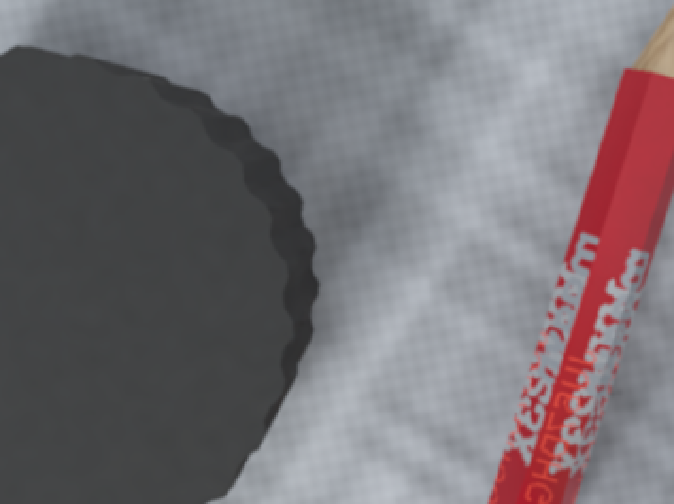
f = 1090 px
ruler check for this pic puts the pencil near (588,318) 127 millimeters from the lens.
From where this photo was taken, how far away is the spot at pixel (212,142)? 108 millimeters
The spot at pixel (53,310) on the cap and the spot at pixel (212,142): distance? 23 millimeters
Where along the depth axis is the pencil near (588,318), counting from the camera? 127 millimeters
